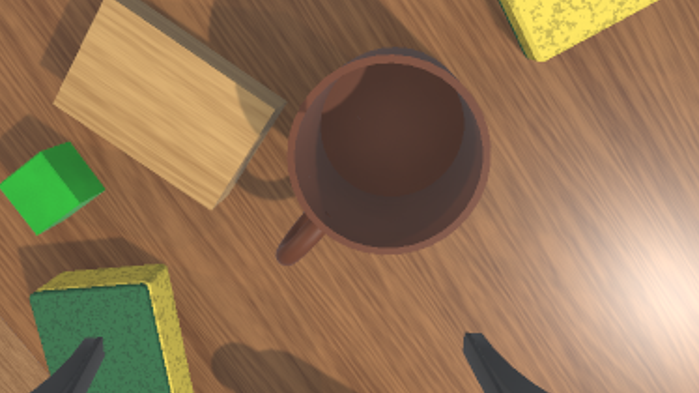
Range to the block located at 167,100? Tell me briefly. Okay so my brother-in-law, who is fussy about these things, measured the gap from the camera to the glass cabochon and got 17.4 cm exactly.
The z-distance from the camera to the block located at 167,100 is 31.6 cm.
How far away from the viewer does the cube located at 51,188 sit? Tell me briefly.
The camera sees the cube located at 51,188 at a depth of 33.4 cm.
